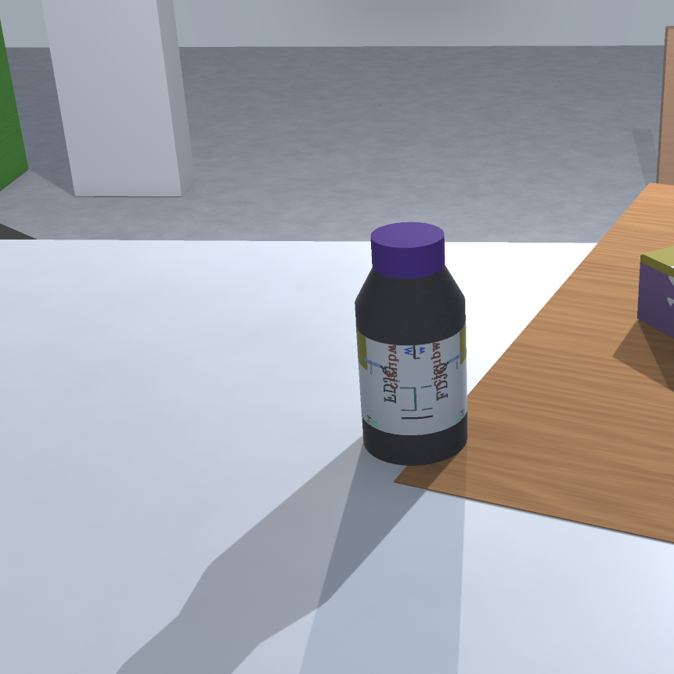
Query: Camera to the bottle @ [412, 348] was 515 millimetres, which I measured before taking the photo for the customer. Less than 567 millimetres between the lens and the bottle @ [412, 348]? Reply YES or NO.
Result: YES.
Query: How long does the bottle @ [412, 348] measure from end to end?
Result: It's 113 millimetres long.
